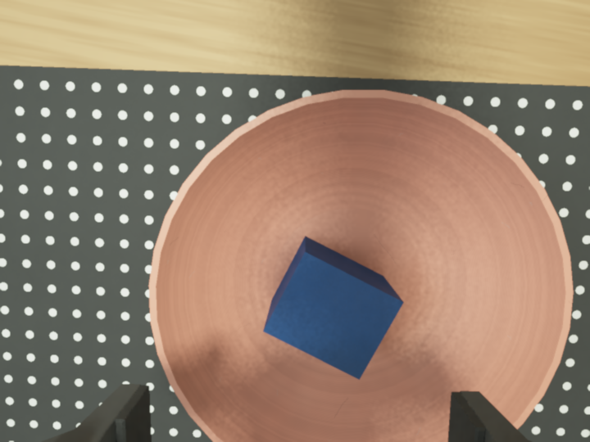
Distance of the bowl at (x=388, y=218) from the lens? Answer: About 19.6 cm
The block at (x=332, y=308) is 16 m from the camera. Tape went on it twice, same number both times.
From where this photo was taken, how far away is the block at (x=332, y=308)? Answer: It looks closer to 15.9 cm, so I'd double-check that 16 m.
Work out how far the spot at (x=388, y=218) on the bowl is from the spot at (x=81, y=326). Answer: About 17.8 cm
